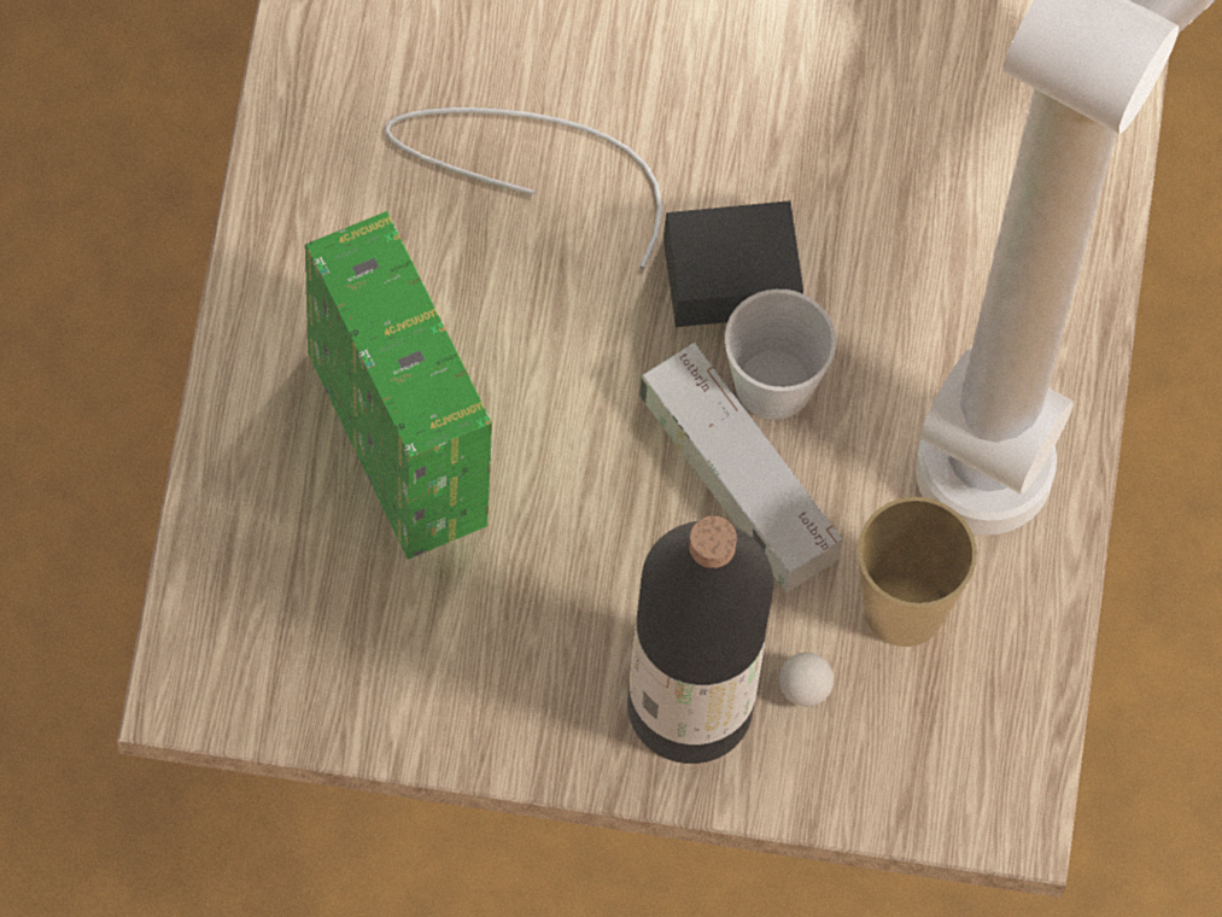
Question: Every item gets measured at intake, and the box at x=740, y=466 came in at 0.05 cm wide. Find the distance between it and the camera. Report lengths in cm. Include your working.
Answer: 0.05 cm can't be right, so I'll go by the picture.
True size: about 5.2 cm
Endpoints: (711, 489), (770, 445)
Size in the image = sqrt((770 - 711)^2 + (489 - 445)^2) = 74 px
Focal length: about 5970 px
Distance = focal length * true size / size in the image = 5970 * 5.2 / 74 = 419.5 cm
